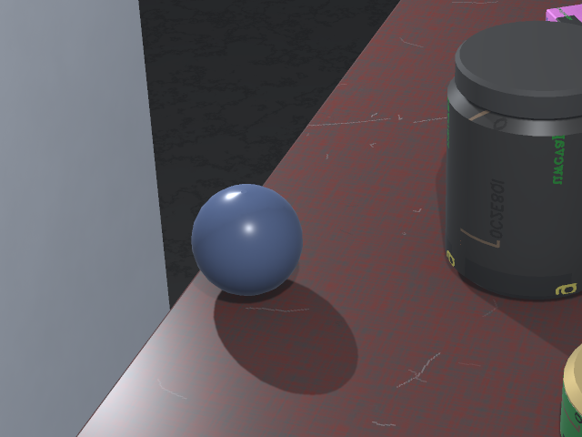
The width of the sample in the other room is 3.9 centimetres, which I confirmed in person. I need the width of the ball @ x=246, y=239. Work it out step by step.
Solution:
Distance ≈ 73.3 cm
Edges: (191, 239), (302, 239)
Apparent size = 302 − 191 = 111 px
Focal length ≈ 1510 px
Actual size = distance × apparent size ÷ focal length = 73.3 × 111 ÷ 1510 = 5.4 cm
